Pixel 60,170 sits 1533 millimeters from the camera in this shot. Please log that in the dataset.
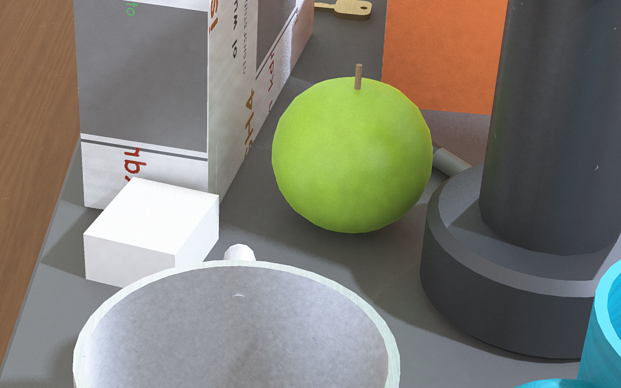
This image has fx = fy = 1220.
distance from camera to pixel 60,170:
1533 millimeters
